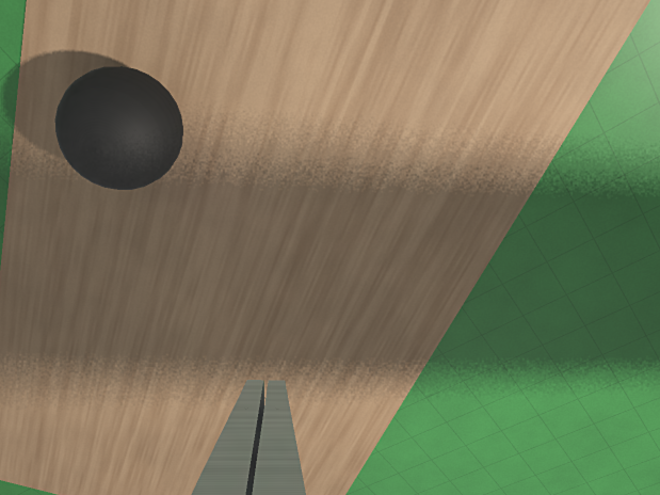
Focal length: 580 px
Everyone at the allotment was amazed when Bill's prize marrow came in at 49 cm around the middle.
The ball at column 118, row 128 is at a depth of 19 cm.
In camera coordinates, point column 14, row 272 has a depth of 26 cm.
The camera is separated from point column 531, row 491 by 33 cm.
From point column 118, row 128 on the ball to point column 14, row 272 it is 12 cm.
